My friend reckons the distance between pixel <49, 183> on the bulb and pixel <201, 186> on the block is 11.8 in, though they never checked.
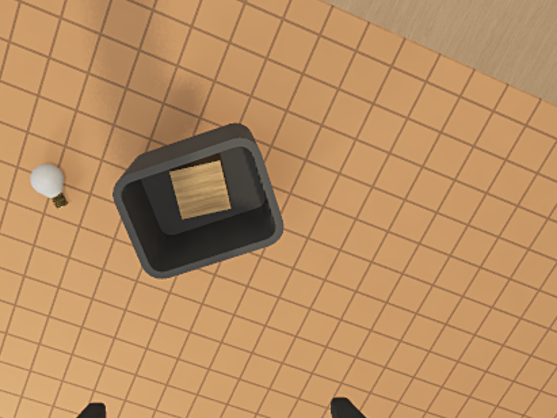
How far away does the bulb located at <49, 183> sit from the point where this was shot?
15.8 in
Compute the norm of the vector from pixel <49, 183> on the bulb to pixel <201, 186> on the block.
6 in
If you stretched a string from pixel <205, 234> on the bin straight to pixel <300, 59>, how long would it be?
7.9 in
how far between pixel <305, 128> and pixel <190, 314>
9.8 in
